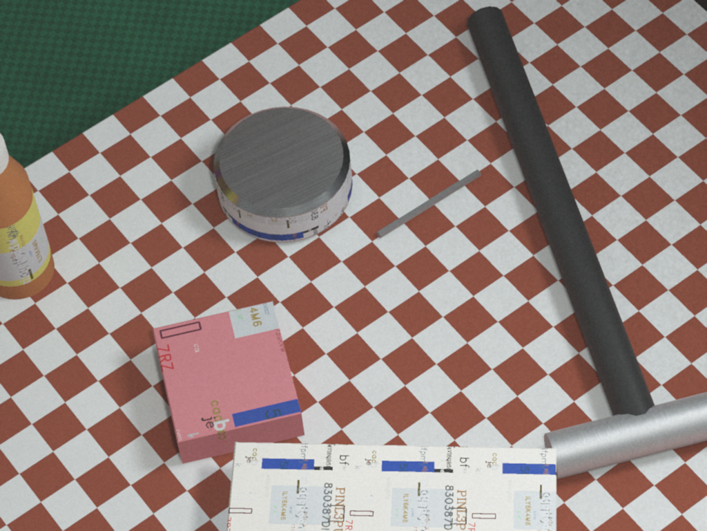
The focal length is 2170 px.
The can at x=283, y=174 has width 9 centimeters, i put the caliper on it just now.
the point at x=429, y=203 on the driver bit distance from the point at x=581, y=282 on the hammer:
13 centimeters
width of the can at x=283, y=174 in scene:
9 centimeters
